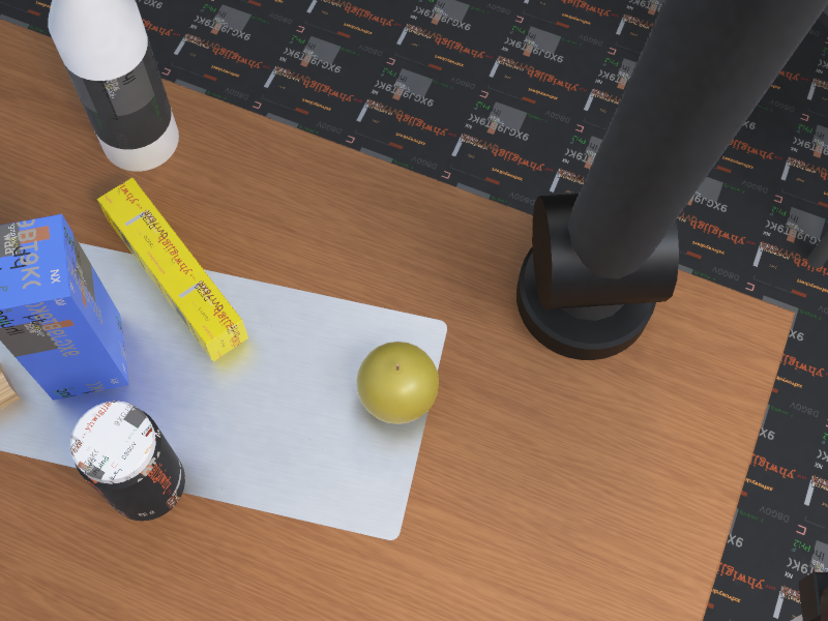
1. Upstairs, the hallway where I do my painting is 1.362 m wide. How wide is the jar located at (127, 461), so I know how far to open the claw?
about 0.065 m
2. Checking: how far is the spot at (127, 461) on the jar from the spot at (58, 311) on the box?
about 0.125 m
